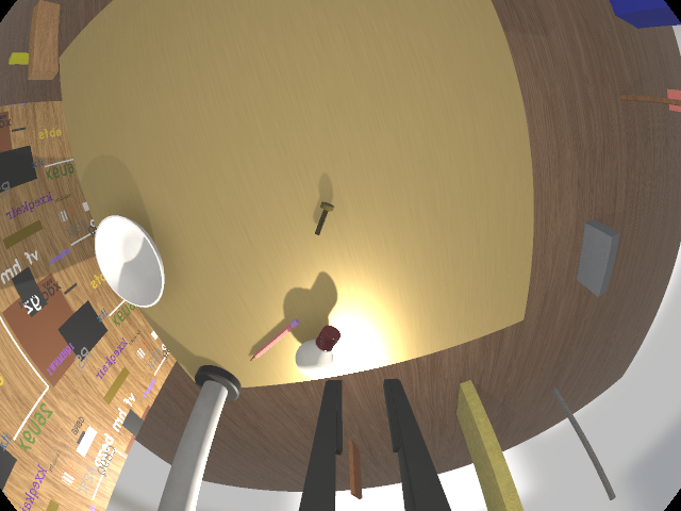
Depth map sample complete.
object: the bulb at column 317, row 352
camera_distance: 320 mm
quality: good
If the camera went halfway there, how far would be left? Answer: 160 mm
